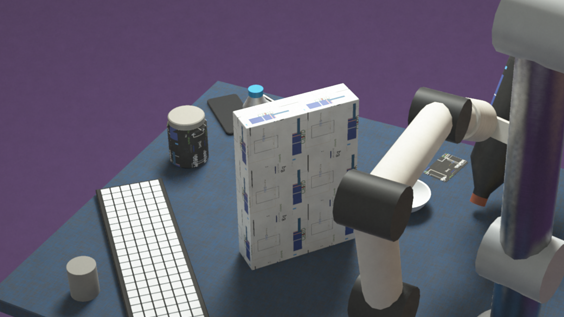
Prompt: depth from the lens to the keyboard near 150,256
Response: It's roughly 193 cm from the lens.

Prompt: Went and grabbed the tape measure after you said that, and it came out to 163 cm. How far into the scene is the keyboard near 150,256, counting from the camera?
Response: Depth: 163 cm.

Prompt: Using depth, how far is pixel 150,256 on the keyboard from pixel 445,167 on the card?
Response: 53 cm

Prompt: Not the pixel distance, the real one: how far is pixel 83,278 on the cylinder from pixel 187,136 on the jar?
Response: It comes to 35 cm.

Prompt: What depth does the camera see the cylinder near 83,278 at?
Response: It's 154 cm away.

